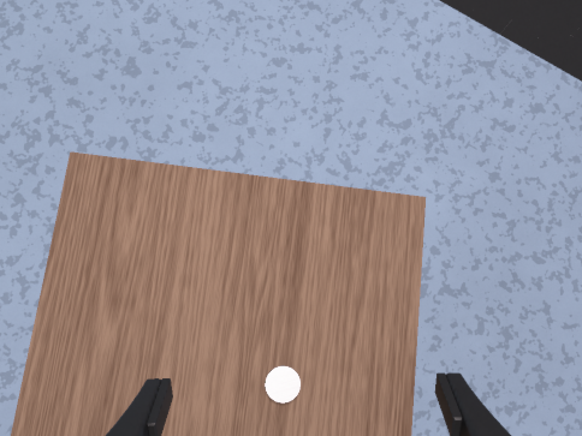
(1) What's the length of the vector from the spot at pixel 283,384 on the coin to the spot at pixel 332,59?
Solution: around 20 centimetres
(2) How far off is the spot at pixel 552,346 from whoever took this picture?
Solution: around 32 centimetres
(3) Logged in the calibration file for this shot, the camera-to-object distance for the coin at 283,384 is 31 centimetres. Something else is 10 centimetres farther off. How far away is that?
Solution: 41 centimetres
